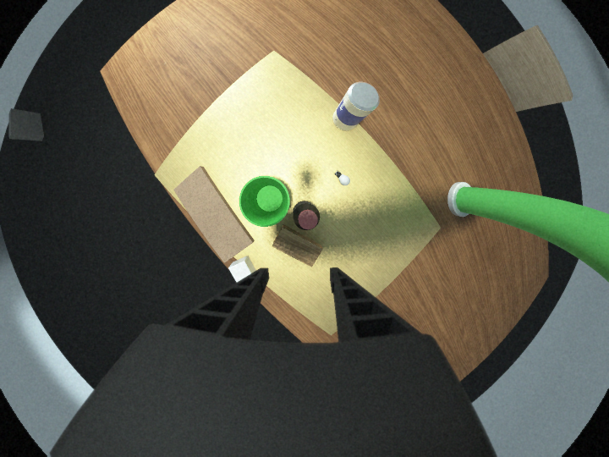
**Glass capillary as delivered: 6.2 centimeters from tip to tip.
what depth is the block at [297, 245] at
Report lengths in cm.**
Along the camera's viewing axis, the block at [297, 245] is 41.7 centimeters out.

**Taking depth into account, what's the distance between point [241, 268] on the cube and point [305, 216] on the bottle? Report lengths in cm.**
The Euclidean distance from point [241, 268] on the cube to point [305, 216] on the bottle measures 18.3 centimeters.

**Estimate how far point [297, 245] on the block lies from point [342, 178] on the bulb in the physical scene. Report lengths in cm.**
The straight-line distance between point [342, 178] on the bulb and point [297, 245] on the block is 16 centimeters.

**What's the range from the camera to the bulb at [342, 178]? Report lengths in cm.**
The bulb at [342, 178] is at a depth of 41.3 centimeters.

